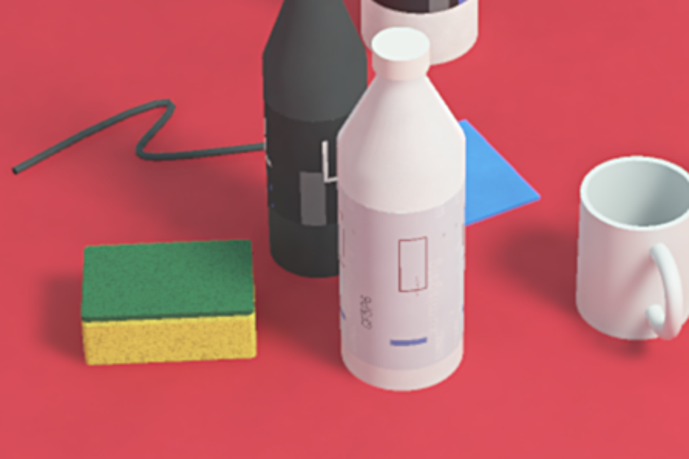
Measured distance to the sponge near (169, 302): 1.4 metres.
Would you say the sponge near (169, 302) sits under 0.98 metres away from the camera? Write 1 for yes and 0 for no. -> 0
